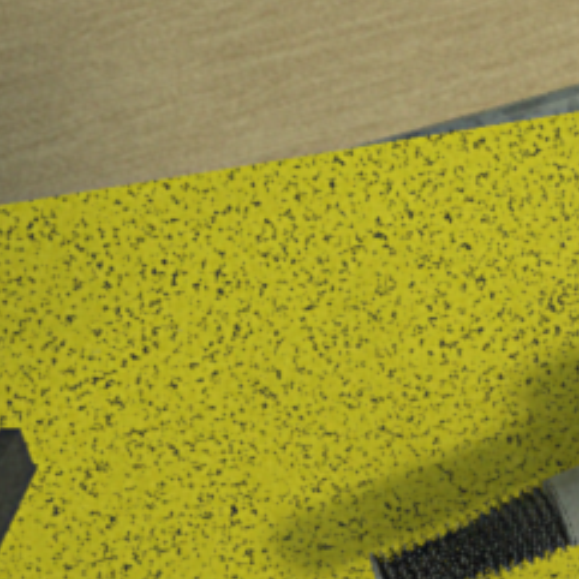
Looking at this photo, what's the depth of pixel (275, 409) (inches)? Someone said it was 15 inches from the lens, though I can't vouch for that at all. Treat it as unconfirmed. 9.6
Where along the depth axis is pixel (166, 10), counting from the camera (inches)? 41.4
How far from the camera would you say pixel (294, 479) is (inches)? 9.7
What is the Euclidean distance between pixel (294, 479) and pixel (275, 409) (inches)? 0.8
